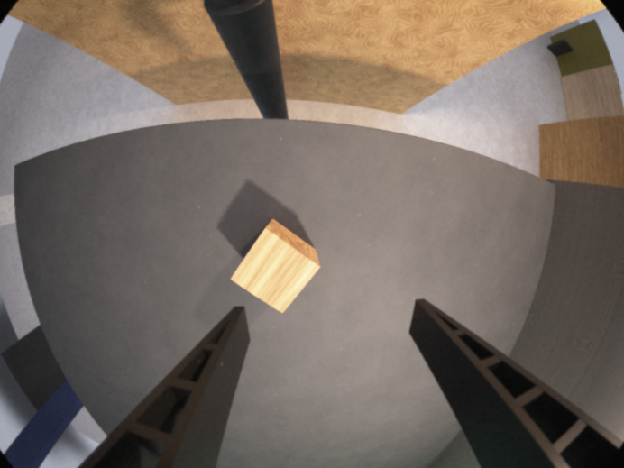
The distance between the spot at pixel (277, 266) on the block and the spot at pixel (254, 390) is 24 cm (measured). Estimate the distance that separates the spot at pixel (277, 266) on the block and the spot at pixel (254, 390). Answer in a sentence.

From the spot at pixel (277, 266) on the block to the spot at pixel (254, 390) it is 24 cm.

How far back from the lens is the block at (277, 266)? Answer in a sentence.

The camera is separated from the block at (277, 266) by 19.5 cm.

